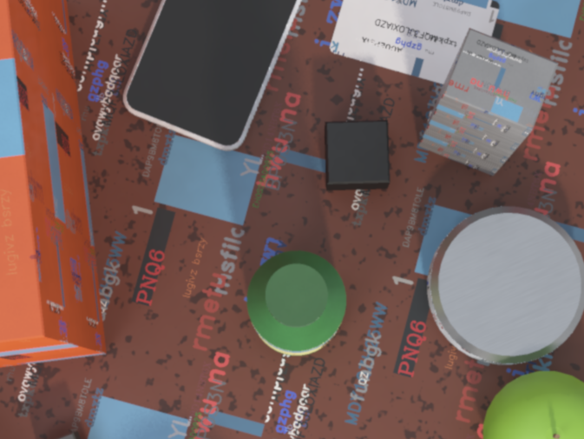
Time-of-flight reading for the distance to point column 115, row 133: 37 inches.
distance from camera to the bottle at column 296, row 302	31.6 inches
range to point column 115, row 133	37 inches
